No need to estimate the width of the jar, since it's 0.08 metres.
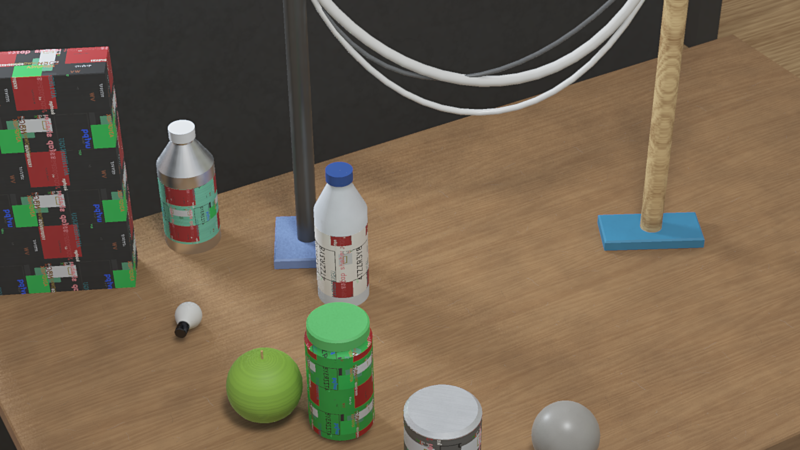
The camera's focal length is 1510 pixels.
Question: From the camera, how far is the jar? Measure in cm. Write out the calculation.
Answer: Actual size: about 8.0 cm (as stated)
Edge pixels: (306, 372), (373, 370)
Size in the image = sqrt((373 - 306)^2 + (372 - 370)^2) = 67 px
Depth = focal length * actual size / size in the image = 1510 * 8.0 / 67 = 180.3 cm
